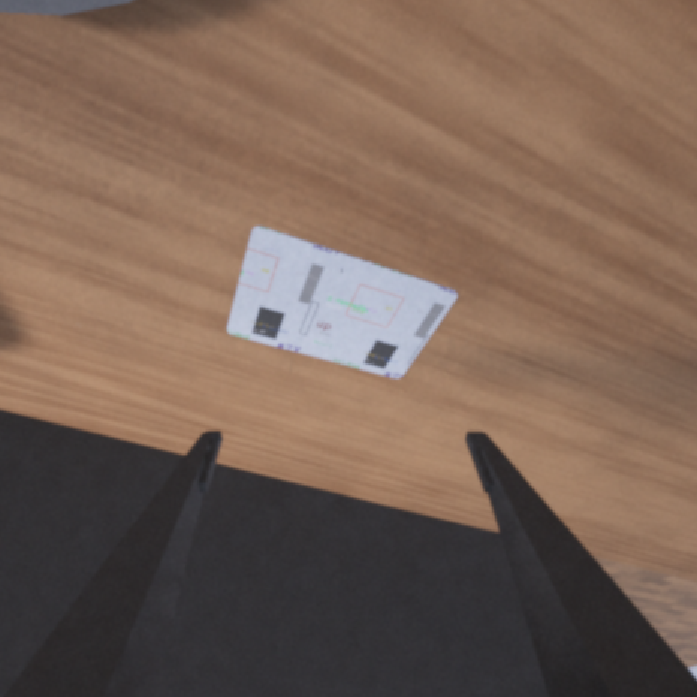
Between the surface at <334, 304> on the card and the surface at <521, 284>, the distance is 7.6cm.
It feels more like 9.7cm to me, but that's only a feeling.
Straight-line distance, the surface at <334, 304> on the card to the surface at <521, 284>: 7.6cm.
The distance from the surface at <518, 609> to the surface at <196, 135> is 64.8cm.
